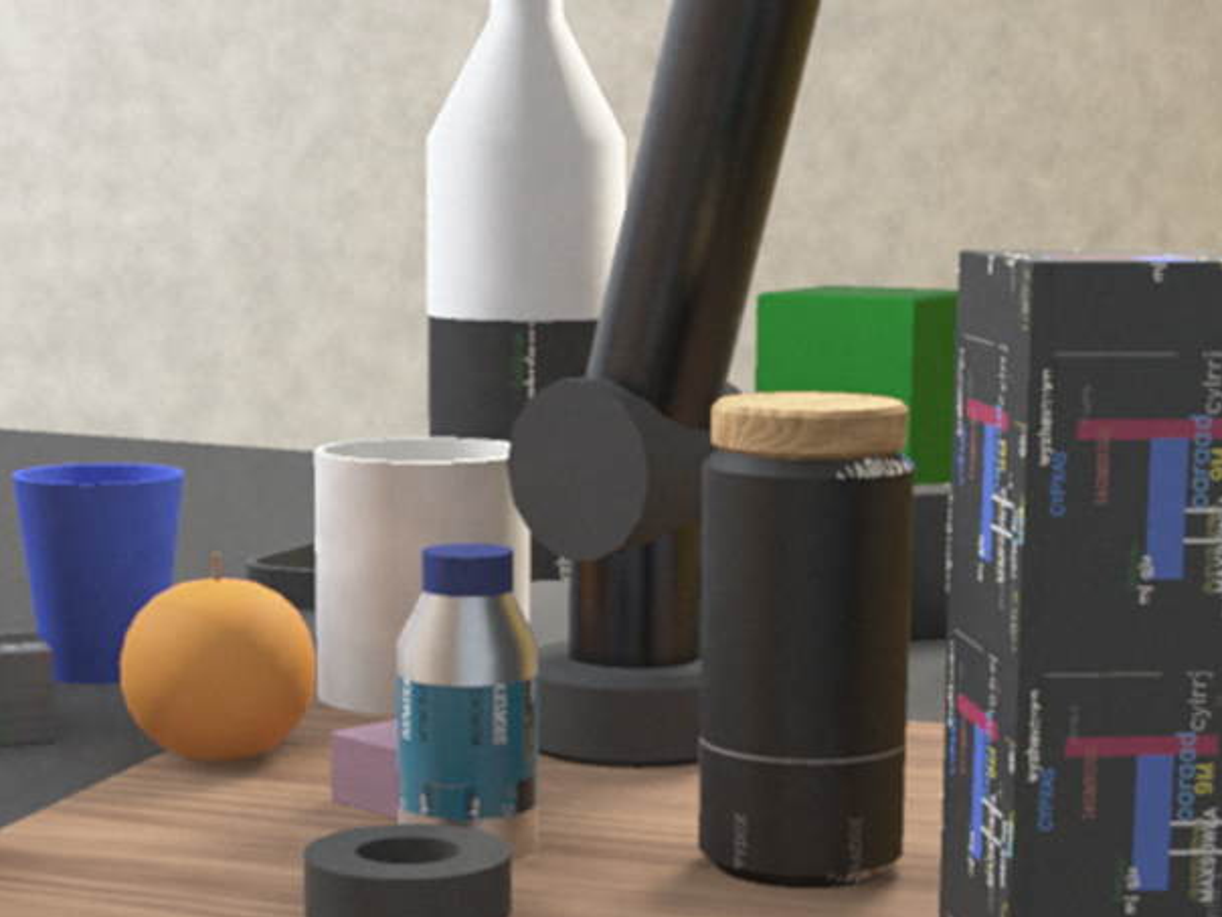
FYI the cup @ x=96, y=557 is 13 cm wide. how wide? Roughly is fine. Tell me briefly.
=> 13 cm, as you mentioned.
